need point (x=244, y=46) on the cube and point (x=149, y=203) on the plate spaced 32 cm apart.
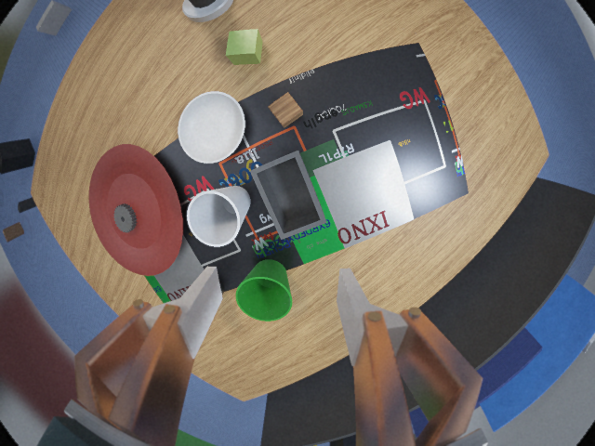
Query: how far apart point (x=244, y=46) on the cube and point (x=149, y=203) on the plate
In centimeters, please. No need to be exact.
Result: 30 cm.
